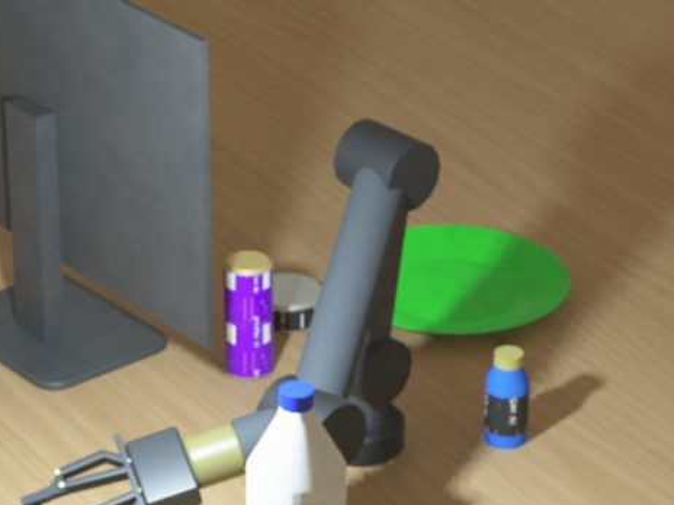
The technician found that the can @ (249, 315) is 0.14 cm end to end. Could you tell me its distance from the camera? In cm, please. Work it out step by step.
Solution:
0.14 cm can't be right, so I'll go by the picture.
True size ≈ 14.0 cm
Edge pixels: (247, 251), (247, 379)
Apparent size = 379 - 251 = 128 px
Focal length ≈ 3050 px
Depth = focal length * true size / apparent size = 3050 * 14.0 / 128 = 333.6 cm
